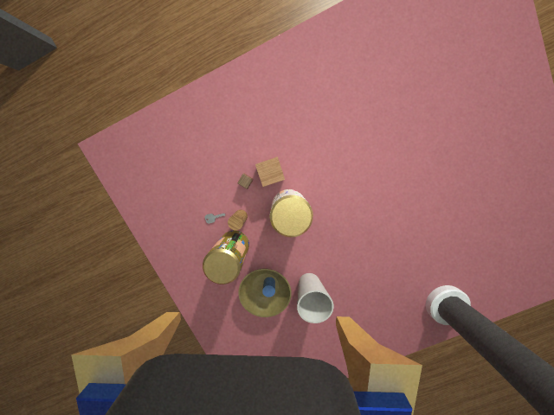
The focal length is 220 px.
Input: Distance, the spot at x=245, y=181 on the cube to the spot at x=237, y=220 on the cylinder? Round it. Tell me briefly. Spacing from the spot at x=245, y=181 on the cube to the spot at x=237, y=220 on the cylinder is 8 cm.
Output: From what you told me, 8 cm.
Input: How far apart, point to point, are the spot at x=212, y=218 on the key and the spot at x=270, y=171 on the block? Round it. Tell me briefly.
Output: 17 cm
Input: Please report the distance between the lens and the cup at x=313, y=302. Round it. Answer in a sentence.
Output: The camera is 46 cm from the cup at x=313, y=302.
